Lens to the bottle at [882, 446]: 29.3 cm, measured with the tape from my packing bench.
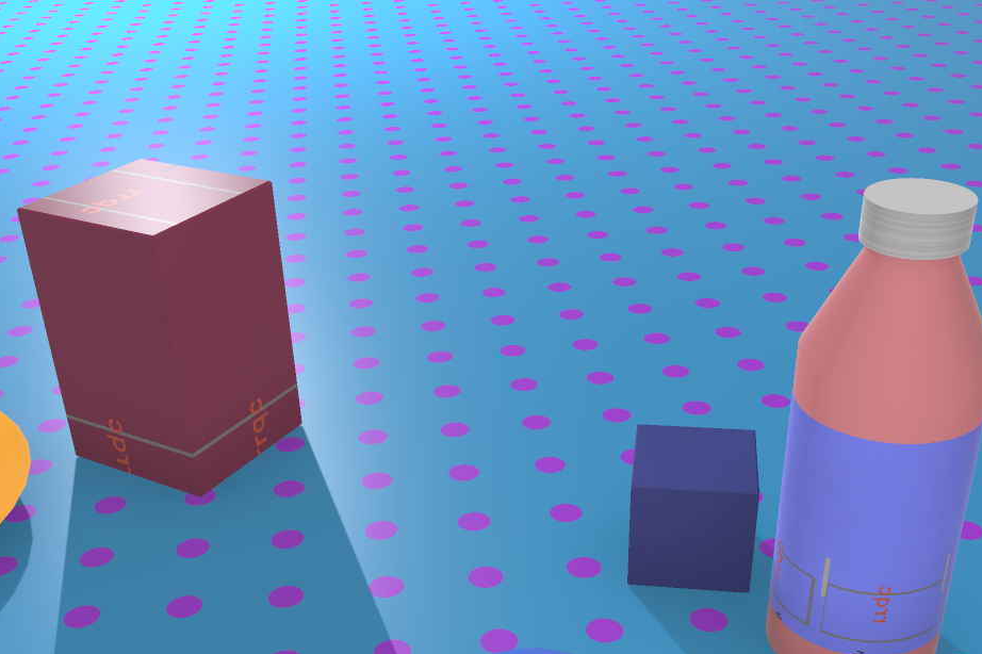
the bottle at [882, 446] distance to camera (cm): 29.3
